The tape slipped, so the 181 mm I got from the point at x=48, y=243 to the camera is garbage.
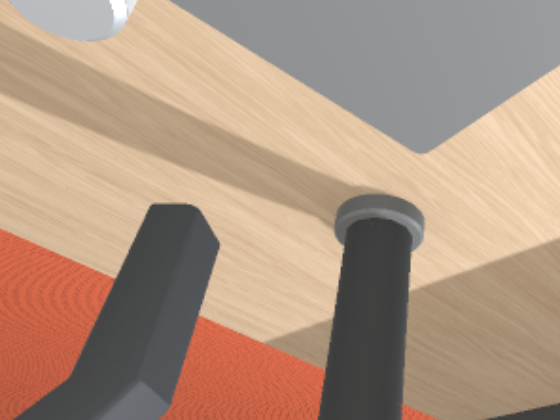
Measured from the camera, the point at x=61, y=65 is 564 mm away.
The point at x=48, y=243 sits 805 mm from the camera.
